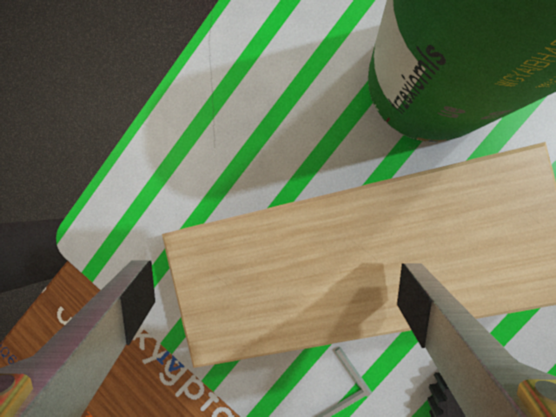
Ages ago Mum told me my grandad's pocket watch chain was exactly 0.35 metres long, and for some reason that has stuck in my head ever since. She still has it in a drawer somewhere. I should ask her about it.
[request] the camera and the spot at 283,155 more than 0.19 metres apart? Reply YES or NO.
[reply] NO
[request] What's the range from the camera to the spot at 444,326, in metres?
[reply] approximately 0.08 metres
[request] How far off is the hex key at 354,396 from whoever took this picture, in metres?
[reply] approximately 0.15 metres
